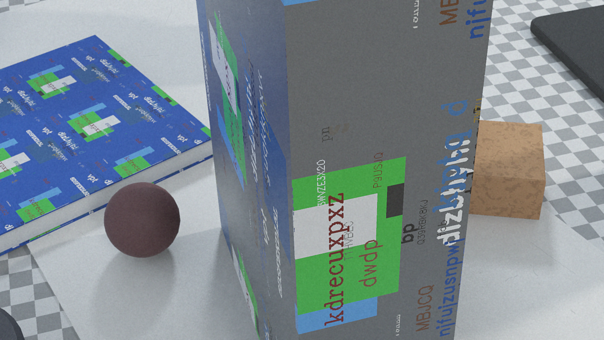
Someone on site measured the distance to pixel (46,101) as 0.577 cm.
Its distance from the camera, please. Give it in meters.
It looks closer to 0.577 m, so I'd double-check that 0.577 cm.

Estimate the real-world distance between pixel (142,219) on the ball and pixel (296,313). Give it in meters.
0.162 m

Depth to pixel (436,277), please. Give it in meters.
0.325 m

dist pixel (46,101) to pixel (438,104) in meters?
0.365 m

